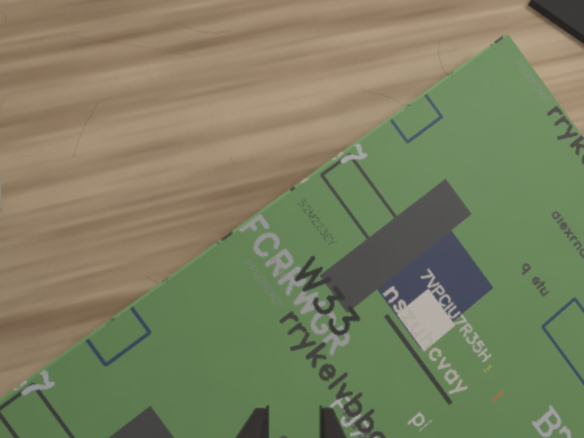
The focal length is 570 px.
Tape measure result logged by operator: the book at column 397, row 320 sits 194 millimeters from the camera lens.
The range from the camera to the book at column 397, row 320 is 194 millimeters.
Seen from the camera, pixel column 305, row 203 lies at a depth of 194 millimeters.
